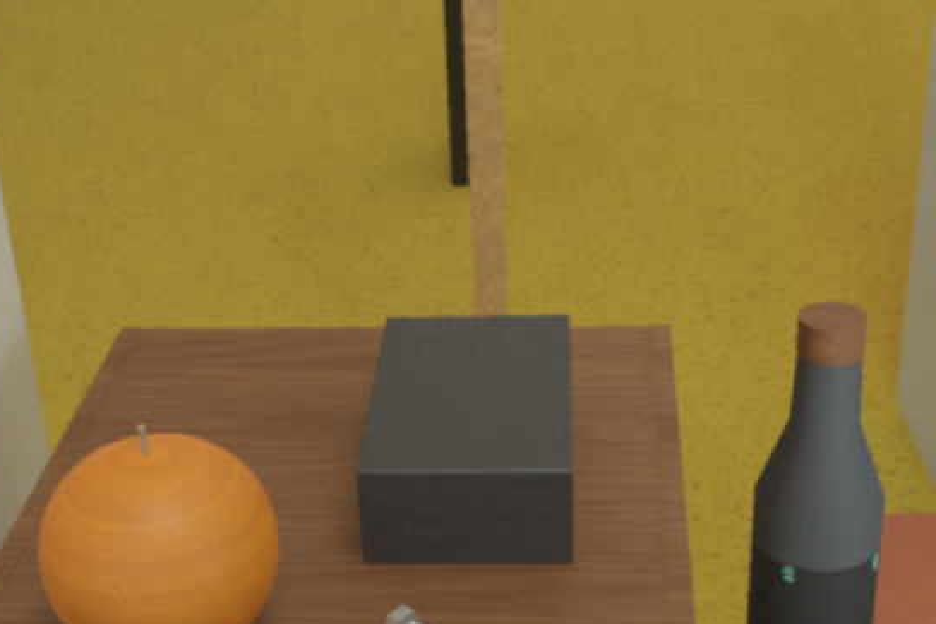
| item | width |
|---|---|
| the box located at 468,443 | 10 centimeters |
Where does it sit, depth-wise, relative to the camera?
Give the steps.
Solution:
True span ≈ 10.0 cm, as given
Opposite edges: (362, 439), (571, 439)
Span in the image = 571 - 362 = 209 px
Focal length ≈ 1680 px
Depth = focal length × true span / span in the image = 1680 × 10.0 / 209 = 80.4 cm
